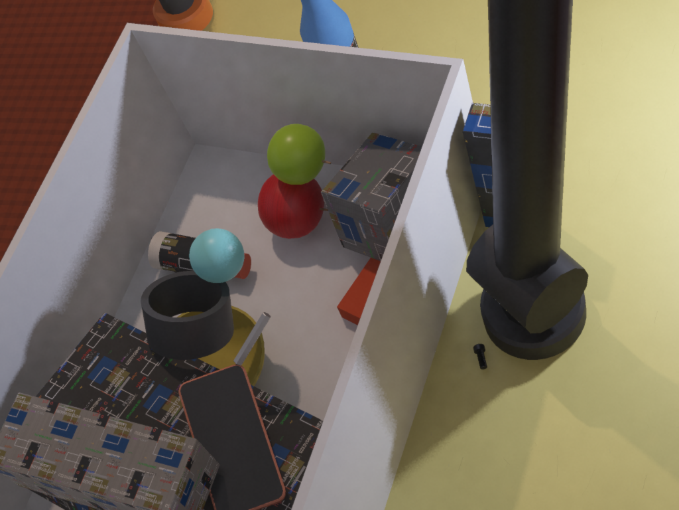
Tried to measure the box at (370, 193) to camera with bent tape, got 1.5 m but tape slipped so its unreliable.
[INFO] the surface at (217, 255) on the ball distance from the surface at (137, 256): 0.258 m
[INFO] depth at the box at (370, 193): 1.238 m
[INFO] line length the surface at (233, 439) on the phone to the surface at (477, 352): 0.286 m
